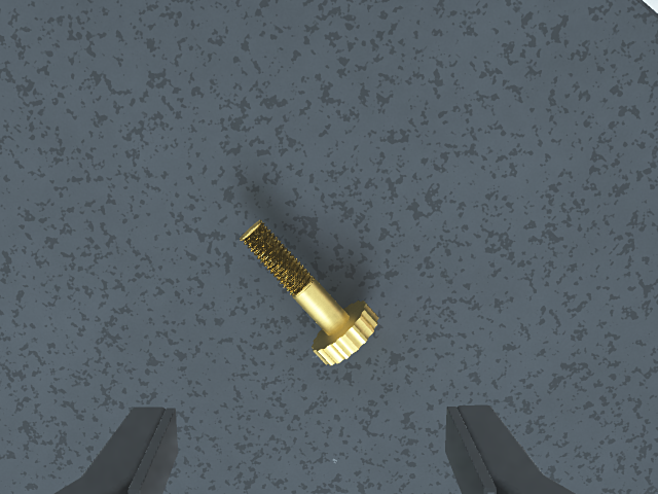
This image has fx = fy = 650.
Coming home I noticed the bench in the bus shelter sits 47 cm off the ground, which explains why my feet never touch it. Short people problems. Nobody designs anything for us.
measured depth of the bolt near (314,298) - 21 cm
